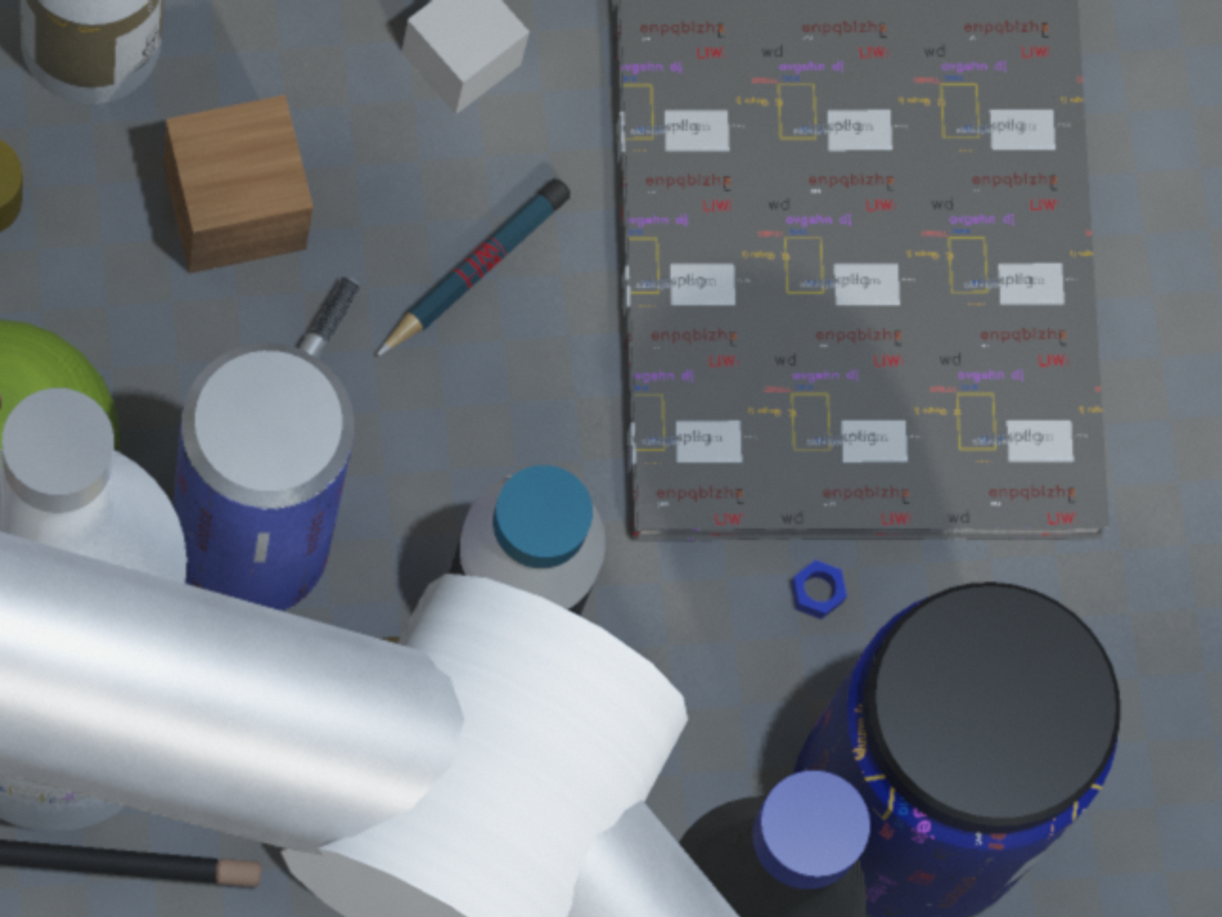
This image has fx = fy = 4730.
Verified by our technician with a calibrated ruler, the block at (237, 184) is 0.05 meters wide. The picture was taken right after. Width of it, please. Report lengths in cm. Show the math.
Real size = 5.0 cm (from the question)
There's nothing to calculate: the width is 5.0 cm.
